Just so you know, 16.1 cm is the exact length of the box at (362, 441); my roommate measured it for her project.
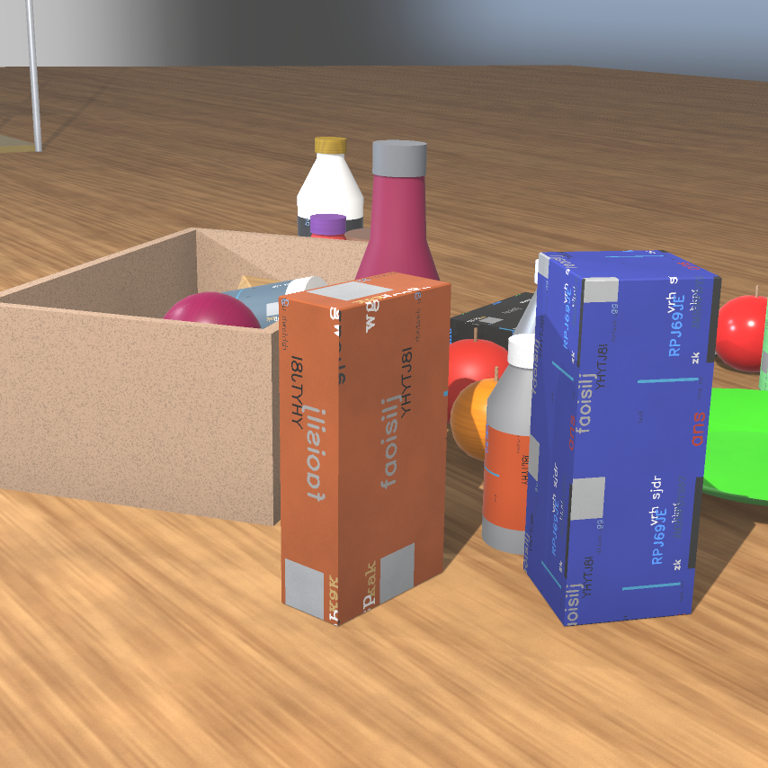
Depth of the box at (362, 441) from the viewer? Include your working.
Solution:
True span = 16.1 cm (from the question)
Endpoints: (365, 278), (365, 611)
Apparent span = 611 - 278 = 333 px
Focal length ≈ 1270 px
Depth = focal length × true span / apparent span = 1270 × 16.1 / 333 = 61.4 cm
